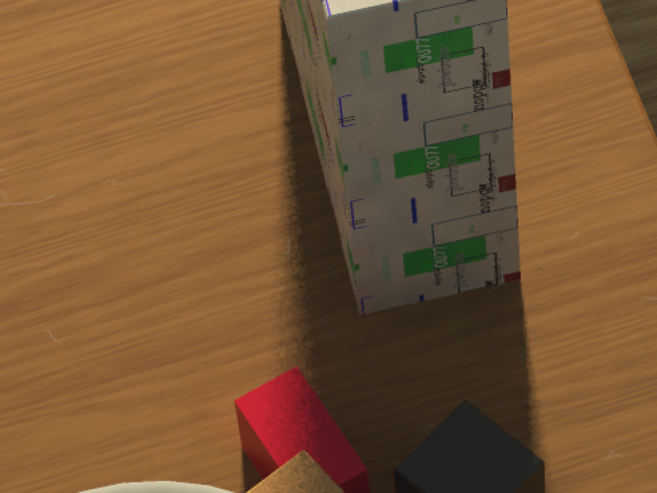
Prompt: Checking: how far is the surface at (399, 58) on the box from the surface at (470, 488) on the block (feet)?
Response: Approximately 0.5 feet.

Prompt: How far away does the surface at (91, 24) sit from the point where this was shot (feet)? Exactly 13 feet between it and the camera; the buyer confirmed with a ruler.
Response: It's 13 feet, as stated.

